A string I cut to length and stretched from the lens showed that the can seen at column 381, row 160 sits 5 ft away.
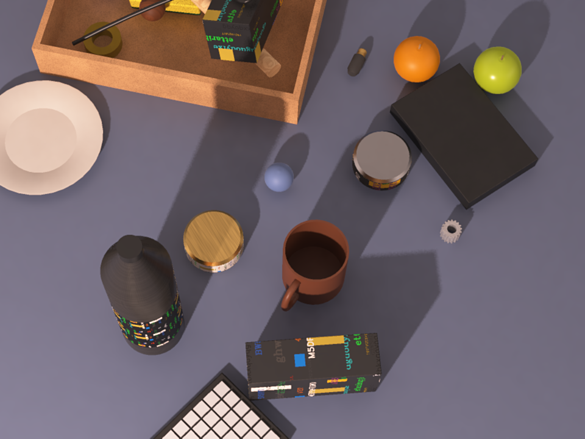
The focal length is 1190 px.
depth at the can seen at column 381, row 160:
5 ft
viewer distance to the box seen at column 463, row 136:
5 ft
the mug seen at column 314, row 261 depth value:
5 ft
